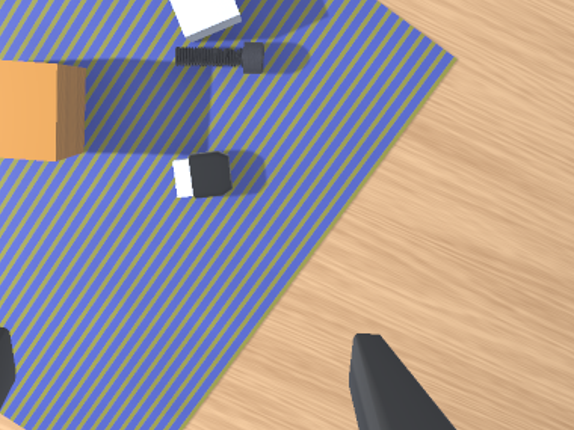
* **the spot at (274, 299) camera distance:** 0.395 m
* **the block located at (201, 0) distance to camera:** 0.326 m
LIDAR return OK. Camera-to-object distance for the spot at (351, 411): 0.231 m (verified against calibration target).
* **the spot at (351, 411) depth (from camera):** 0.231 m
